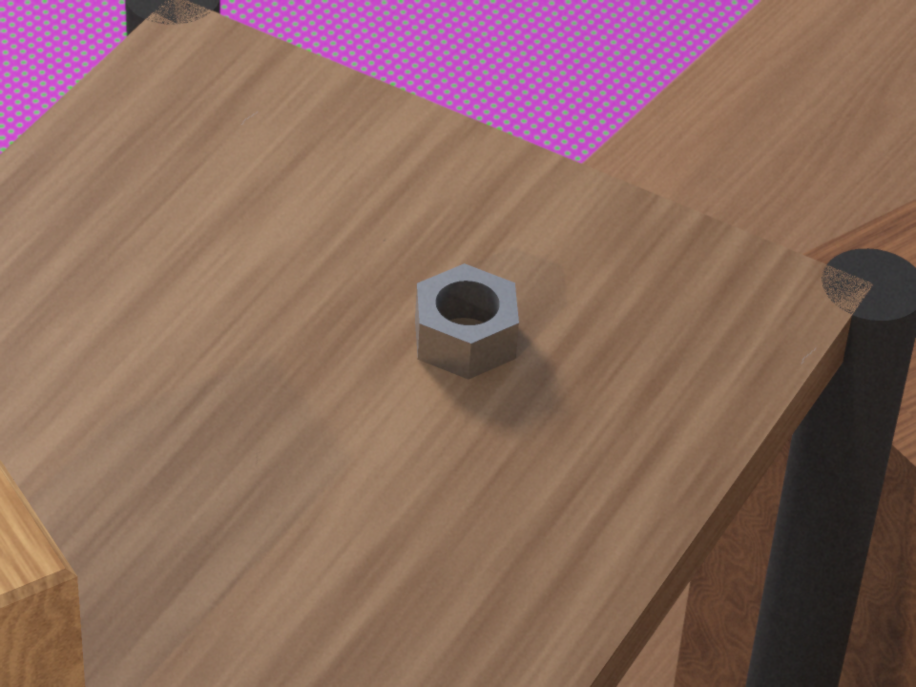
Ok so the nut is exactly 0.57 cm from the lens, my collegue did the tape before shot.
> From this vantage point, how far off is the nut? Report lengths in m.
Roughly 0.575 m. The 0.57 cm figure must have the wrong number or unit.
